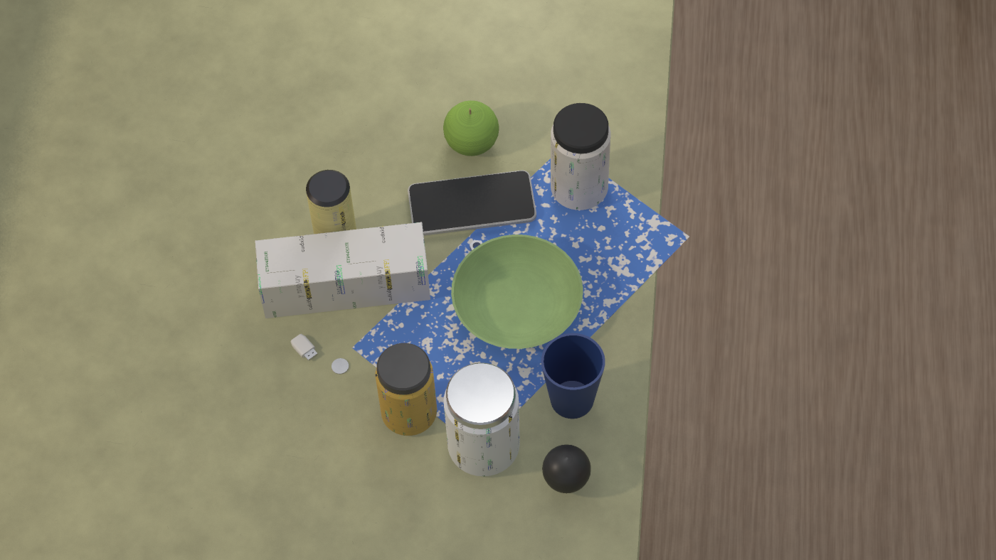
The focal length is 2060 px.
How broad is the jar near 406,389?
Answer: ~0.07 m
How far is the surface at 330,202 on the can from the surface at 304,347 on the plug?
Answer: ~0.18 m
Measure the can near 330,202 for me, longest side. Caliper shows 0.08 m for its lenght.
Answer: 0.08 m
